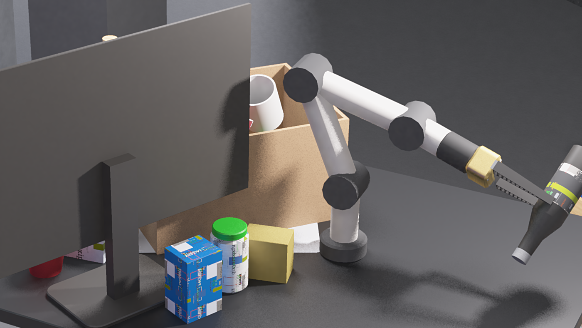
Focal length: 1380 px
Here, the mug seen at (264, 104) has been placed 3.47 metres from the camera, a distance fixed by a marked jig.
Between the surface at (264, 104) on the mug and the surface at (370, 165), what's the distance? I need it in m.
2.31
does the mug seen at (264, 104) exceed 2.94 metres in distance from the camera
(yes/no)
Yes.
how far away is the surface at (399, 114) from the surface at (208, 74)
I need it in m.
0.46
